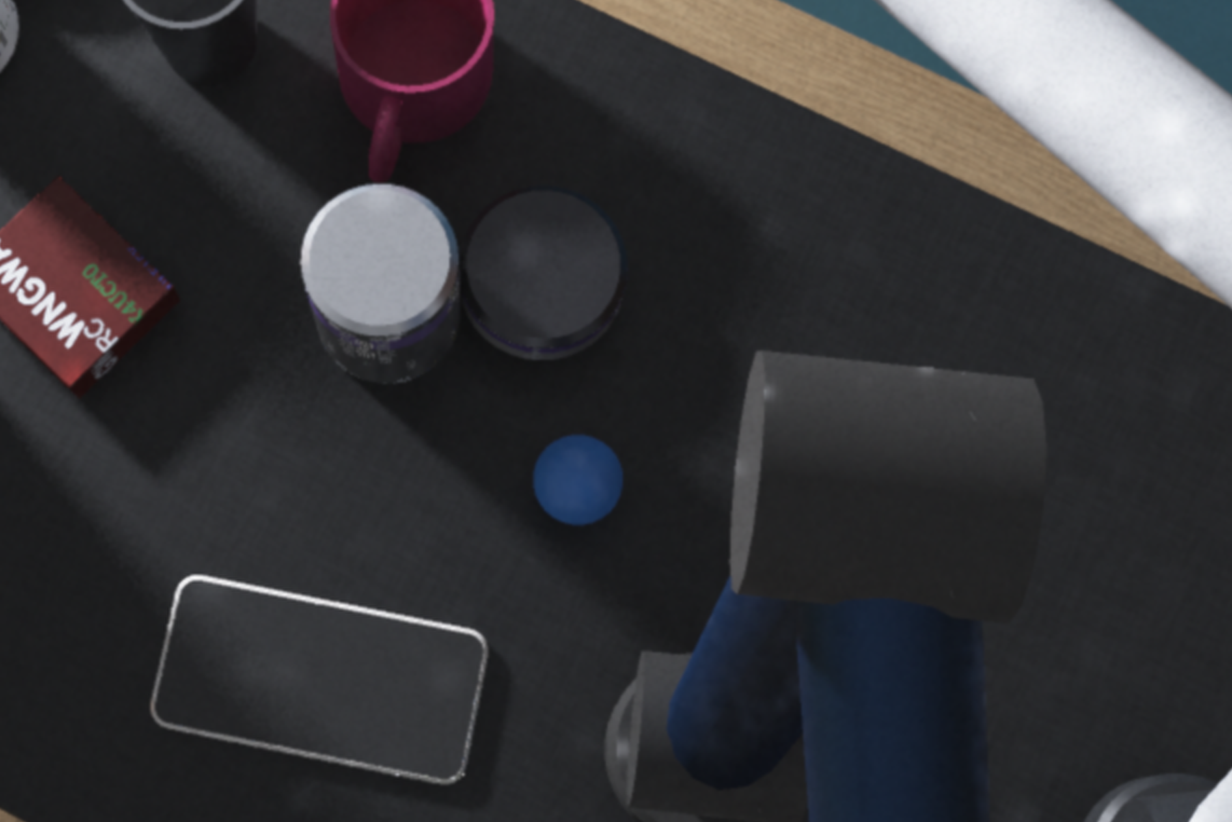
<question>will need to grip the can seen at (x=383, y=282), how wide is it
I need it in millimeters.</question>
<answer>71 millimetres.</answer>
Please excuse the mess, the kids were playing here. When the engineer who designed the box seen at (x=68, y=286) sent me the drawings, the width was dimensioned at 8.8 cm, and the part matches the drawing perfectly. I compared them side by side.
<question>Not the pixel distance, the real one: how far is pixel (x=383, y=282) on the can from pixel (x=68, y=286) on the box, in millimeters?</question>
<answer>178 millimetres.</answer>
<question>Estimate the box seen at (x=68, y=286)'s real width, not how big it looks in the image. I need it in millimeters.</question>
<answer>88 millimetres.</answer>
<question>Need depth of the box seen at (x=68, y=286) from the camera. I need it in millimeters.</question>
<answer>1118 millimetres.</answer>
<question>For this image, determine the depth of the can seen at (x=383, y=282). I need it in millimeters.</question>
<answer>1032 millimetres.</answer>
